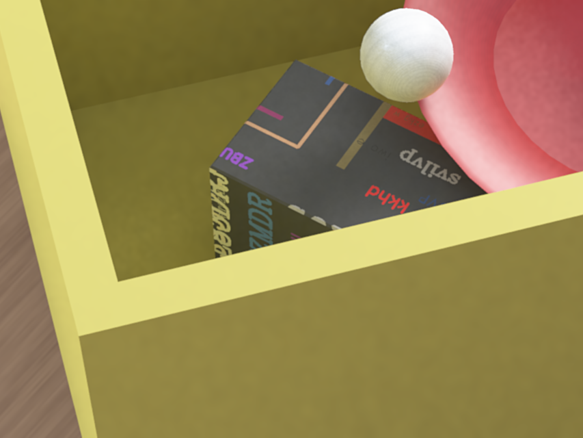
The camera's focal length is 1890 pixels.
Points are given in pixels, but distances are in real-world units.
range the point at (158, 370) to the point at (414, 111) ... 31.8 cm
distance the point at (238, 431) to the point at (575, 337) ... 10.4 cm
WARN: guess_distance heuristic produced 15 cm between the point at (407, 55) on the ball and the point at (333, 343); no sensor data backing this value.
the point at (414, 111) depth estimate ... 80.2 cm
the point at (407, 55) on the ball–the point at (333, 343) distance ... 16.2 cm
